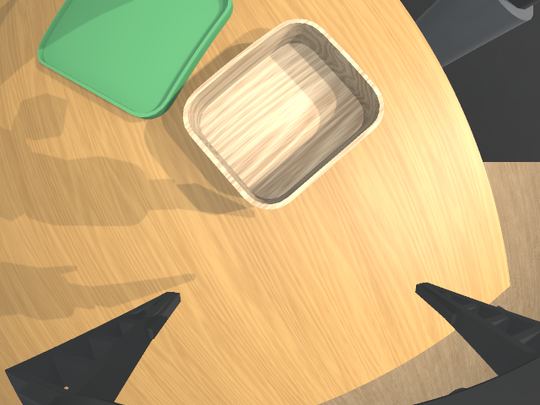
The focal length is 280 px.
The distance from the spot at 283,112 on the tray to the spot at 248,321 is 16.9 cm.
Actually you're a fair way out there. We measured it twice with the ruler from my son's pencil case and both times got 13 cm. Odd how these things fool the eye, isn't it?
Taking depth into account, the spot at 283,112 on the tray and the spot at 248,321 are 13 cm apart.
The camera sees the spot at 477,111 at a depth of 41.4 cm.
